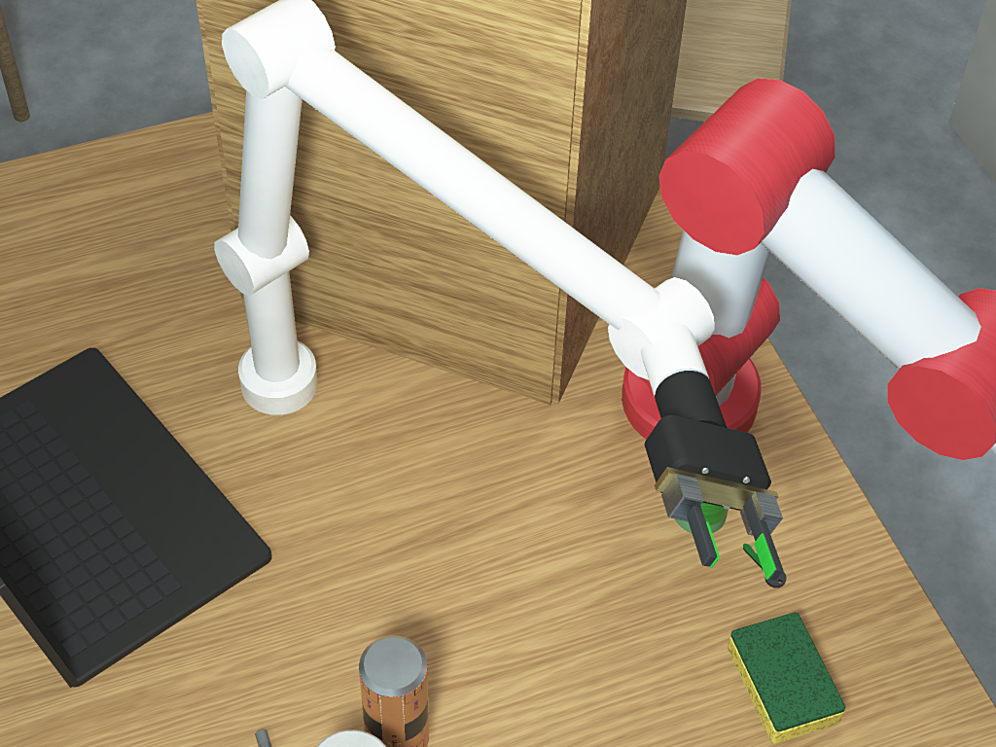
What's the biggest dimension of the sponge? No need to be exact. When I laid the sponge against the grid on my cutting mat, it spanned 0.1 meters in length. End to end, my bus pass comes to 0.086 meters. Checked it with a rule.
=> 0.1 meters
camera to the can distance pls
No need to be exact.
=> 1.3 meters
